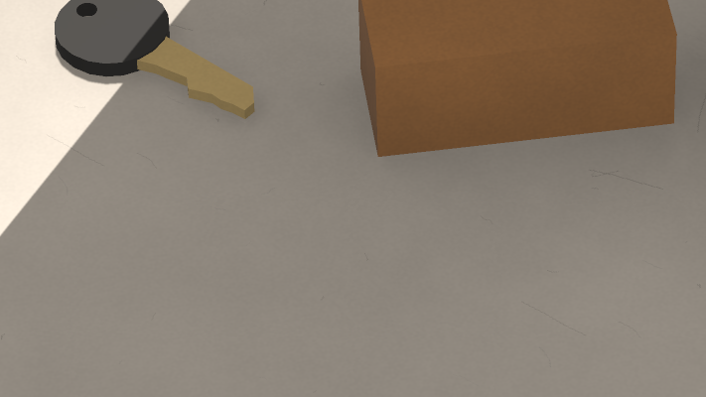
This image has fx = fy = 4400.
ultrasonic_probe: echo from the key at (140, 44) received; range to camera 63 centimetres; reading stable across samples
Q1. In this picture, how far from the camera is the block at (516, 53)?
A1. That's 60.5 centimetres.

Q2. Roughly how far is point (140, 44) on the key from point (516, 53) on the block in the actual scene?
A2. I get 5.8 centimetres.

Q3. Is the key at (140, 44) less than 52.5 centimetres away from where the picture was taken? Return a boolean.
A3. False

